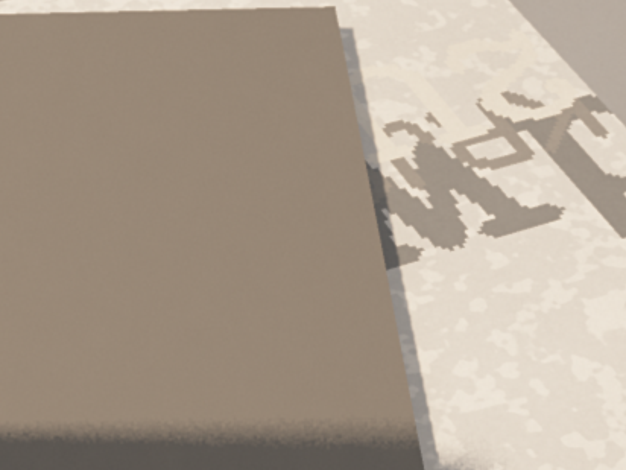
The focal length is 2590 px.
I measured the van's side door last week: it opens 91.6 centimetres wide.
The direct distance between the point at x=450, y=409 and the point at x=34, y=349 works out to 4.8 centimetres.
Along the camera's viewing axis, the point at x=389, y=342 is 29.9 centimetres out.
